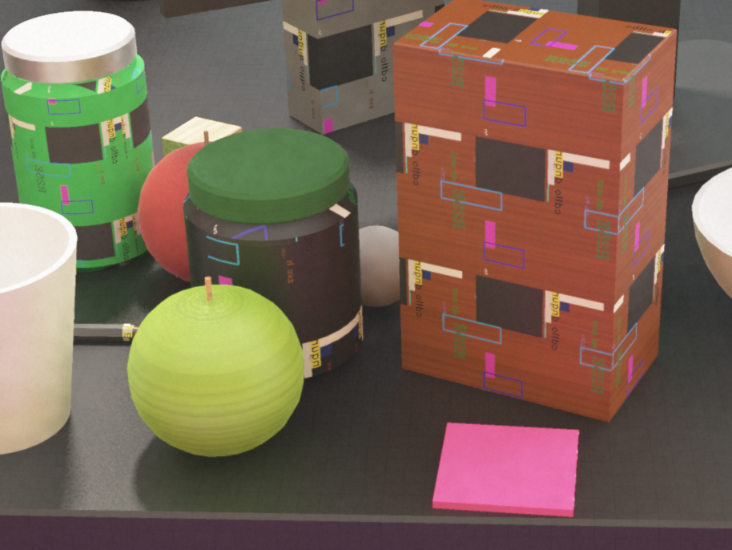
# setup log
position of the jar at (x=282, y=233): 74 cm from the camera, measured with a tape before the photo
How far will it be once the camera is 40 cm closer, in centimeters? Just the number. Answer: 34
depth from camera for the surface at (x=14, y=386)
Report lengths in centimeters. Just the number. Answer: 72.2
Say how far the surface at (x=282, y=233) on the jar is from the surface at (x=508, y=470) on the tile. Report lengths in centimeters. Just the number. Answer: 14.4
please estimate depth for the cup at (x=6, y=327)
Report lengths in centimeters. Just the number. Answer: 70.2
